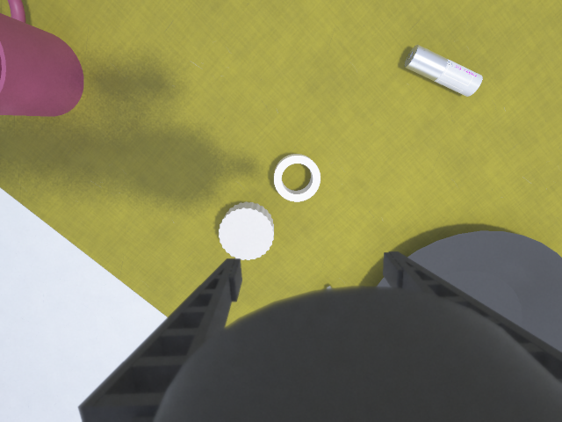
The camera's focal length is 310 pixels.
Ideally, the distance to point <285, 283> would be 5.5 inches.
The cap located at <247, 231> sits 12.8 inches from the camera.
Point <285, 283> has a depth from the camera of 14.6 inches.
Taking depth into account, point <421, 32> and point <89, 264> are 55 inches apart.
